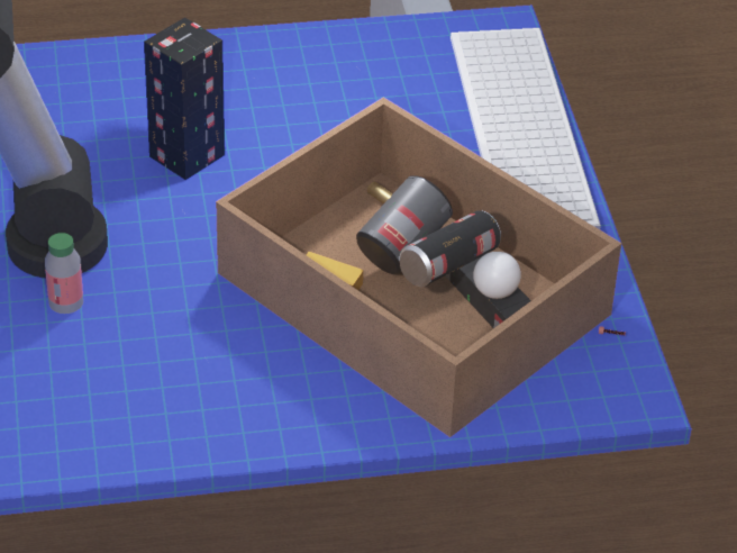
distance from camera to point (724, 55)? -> 4.67 m.
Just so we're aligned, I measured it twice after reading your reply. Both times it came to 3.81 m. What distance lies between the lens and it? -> 3.81 m.
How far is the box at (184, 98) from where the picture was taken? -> 2.28 m.
